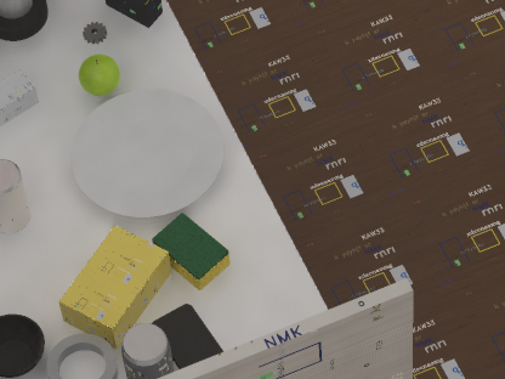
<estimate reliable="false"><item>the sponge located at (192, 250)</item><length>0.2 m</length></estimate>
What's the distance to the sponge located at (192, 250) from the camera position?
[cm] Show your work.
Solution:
Physical span ≈ 11.3 cm
Opposite edges: (164, 228), (217, 273)
Span in the image = √((217 − 164)² + (273 − 228)²) = 70 px
Focal length ≈ 2420 px
Distance from the camera = focal length × physical span / span in the image = 2420 × 11.3 / 70 = 390.7 cm
